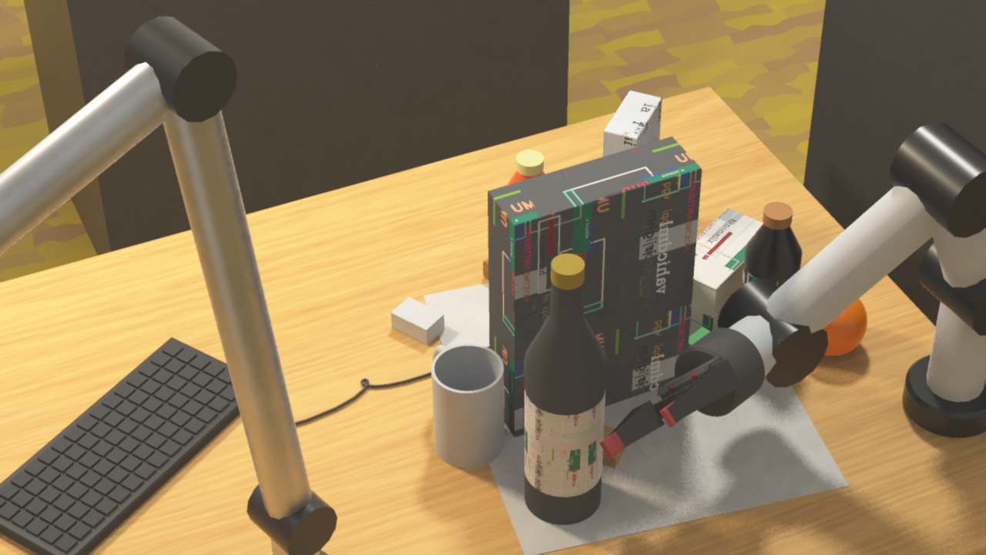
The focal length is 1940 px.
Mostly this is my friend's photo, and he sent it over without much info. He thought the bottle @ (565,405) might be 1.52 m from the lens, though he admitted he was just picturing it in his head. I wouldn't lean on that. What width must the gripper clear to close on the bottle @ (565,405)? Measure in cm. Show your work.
Distance from the camera ≈ 180.7 cm
Edges: (524, 389), (605, 389)
Span in the image = 605 - 524 = 81 px
Physical span = distance from the camera × span in the image / focal length = 180.7 × 81 / 1940 = 7.5 cm
